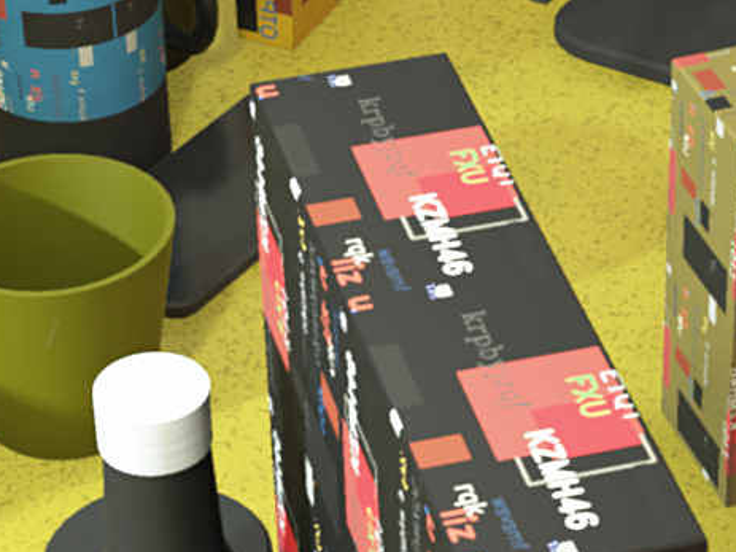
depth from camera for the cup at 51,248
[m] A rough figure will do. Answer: Roughly 1.19 meters.
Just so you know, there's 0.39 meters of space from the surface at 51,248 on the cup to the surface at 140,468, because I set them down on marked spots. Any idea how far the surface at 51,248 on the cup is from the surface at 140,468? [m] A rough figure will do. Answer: 0.39 meters.
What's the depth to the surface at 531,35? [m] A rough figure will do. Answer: Roughly 1.41 meters.
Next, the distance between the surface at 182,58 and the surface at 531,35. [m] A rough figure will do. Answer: Roughly 0.16 meters.
